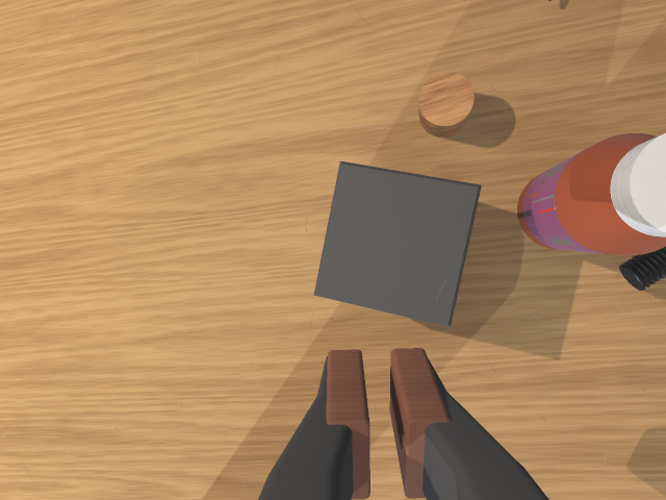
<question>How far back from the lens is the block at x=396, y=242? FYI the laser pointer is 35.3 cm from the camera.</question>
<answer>about 18.8 cm</answer>
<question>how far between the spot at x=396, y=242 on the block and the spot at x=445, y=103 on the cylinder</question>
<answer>about 8.1 cm</answer>
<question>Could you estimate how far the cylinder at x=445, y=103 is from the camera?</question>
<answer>about 21.7 cm</answer>
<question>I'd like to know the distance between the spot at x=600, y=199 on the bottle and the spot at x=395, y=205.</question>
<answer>about 7.6 cm</answer>
